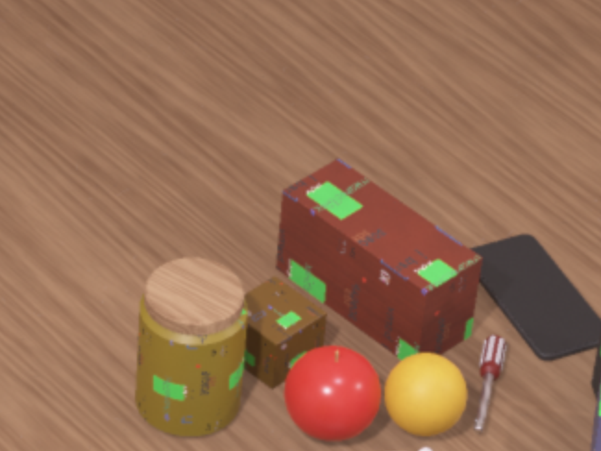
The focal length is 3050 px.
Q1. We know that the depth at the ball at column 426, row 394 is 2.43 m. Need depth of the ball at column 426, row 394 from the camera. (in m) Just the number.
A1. 2.43

